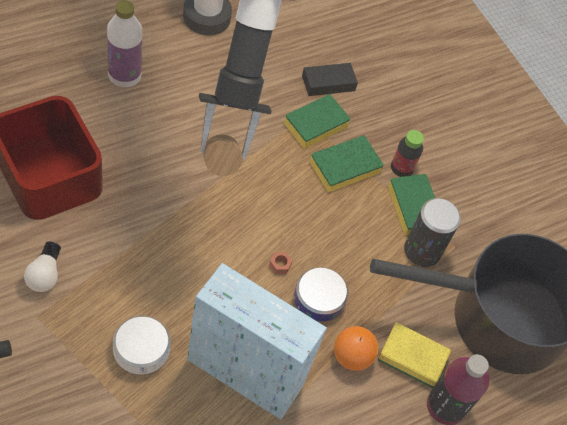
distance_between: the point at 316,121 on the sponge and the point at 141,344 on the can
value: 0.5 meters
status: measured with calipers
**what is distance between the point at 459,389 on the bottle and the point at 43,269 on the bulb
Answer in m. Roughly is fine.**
0.6 meters

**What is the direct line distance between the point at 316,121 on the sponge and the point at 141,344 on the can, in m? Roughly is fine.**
0.5 meters

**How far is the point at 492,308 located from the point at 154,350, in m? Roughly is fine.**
0.5 meters

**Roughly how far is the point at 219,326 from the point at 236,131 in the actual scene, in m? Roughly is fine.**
0.5 meters

